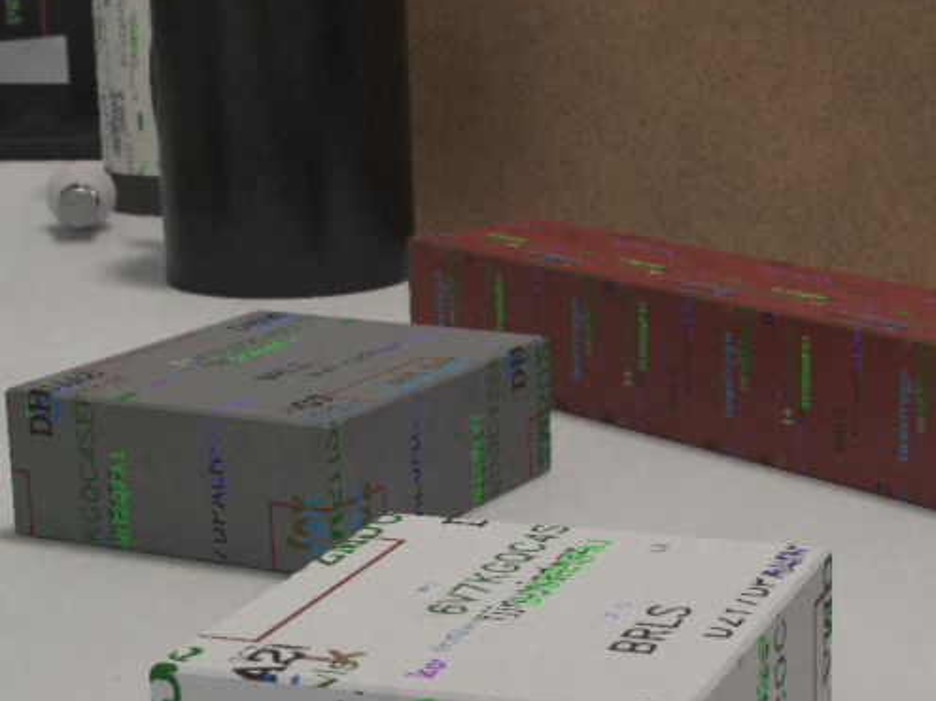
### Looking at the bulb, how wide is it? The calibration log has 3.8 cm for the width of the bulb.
3.8 cm

